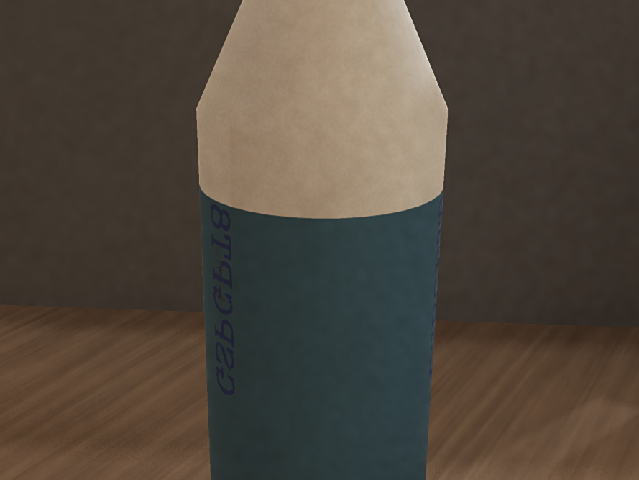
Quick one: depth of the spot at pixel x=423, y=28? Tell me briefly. Close to 0.355 m.
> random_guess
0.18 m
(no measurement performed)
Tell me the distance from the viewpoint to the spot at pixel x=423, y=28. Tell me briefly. Estimated at 0.355 m.
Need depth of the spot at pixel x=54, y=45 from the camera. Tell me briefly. Roughly 0.367 m from the viewpoint.
